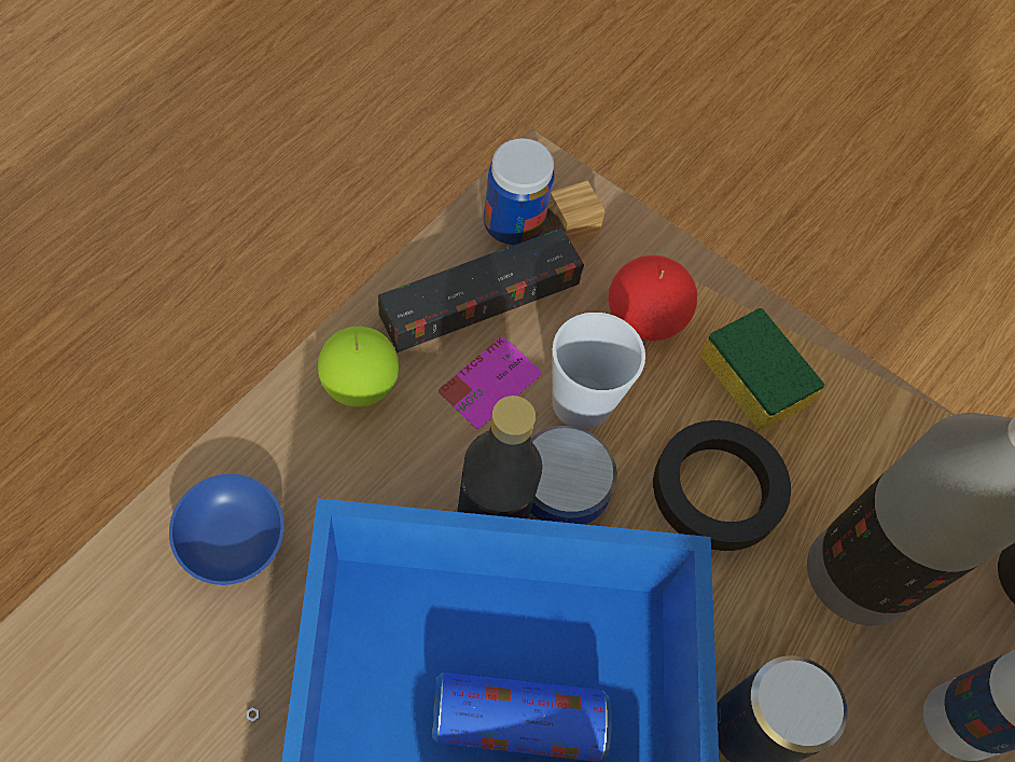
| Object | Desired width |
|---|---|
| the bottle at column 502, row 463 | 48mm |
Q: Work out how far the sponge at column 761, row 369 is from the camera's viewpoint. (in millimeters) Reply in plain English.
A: Relative to the camera, the sponge at column 761, row 369 sits at a depth of 1002mm.
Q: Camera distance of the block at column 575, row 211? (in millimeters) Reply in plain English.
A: The camera is separated from the block at column 575, row 211 by 1092mm.
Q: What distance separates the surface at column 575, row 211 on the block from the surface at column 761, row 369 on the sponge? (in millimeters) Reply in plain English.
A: Measured in 3D, the distance from the surface at column 575, row 211 on the block to the surface at column 761, row 369 on the sponge is 228mm.
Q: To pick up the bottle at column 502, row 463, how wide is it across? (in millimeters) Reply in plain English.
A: The bottle at column 502, row 463 measures 55mm across.
